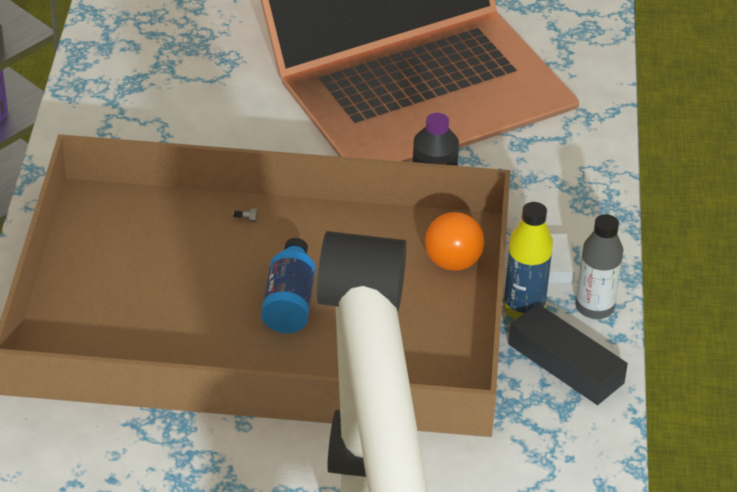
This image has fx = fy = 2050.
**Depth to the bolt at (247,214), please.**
Around 8.9 feet.

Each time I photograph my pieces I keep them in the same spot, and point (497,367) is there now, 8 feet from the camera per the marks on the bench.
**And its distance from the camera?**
That's 8 feet.

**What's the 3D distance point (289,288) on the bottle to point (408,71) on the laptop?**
Straight line: 1.7 feet.

